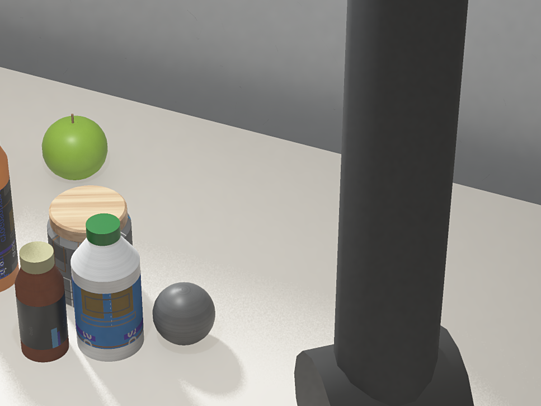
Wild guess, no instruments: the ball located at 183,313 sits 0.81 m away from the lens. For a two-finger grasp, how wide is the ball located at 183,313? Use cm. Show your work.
Depth: about 163.4 cm
Edge pixels: (153, 313), (215, 313)
Size in the image = 215 - 153 = 62 px
Focal length: about 1830 px
Physical size = depth * size in the image / focal length = 163.4 * 62 / 1830 = 5.5 cm
